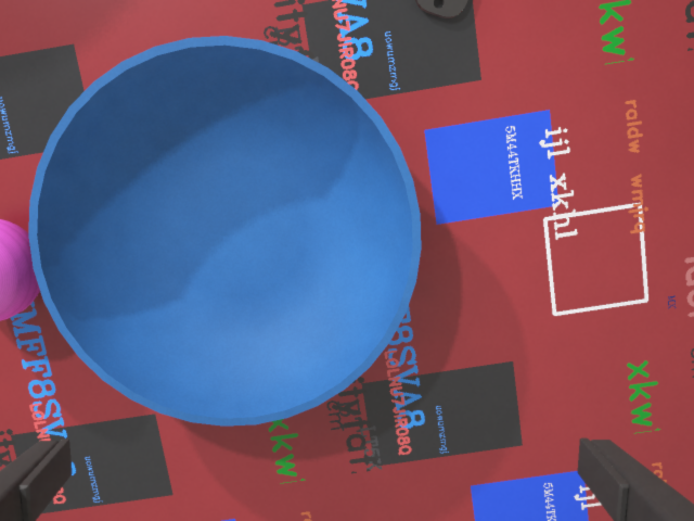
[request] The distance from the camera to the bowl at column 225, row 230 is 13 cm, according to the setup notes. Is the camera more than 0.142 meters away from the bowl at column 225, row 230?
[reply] No
